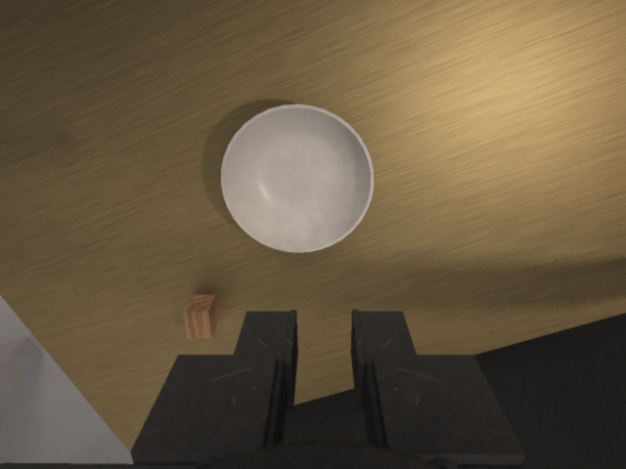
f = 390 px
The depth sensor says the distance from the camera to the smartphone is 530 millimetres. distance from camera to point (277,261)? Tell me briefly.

Estimated at 463 millimetres.

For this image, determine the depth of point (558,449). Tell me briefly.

678 millimetres or so.

